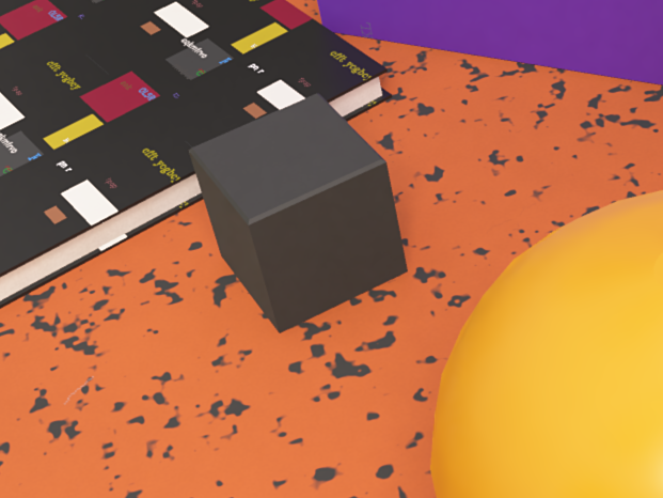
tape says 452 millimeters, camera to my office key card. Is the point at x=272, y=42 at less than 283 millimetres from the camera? Nope.
